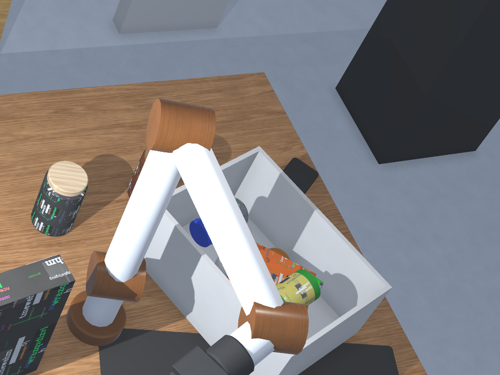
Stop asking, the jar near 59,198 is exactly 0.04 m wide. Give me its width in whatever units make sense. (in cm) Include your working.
Physical size = 4.0 cm, as given
There's nothing to calculate: the width is 4.0 cm.
